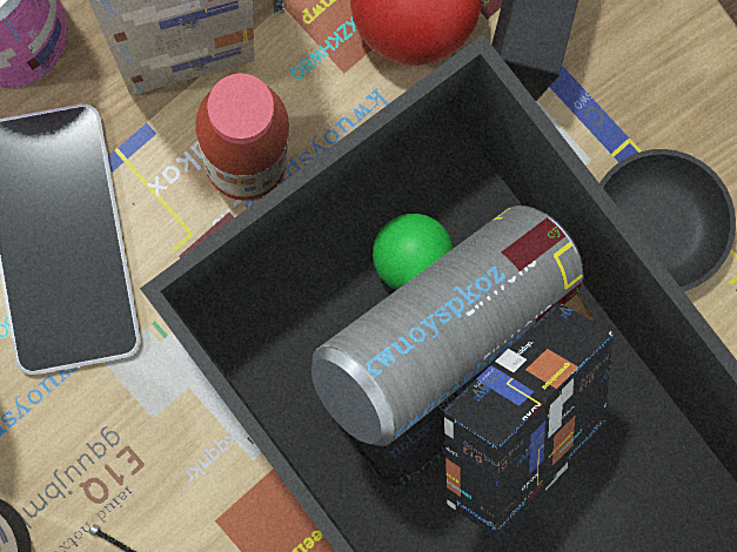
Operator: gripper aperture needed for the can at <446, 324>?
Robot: It's about 51 millimetres across.
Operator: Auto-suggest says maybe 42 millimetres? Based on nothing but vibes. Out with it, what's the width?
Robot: That'd be about 51 millimetres.
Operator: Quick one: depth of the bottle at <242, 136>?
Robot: 615 millimetres, roughly.
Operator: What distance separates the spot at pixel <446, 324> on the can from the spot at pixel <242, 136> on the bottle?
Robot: Roughly 125 millimetres.
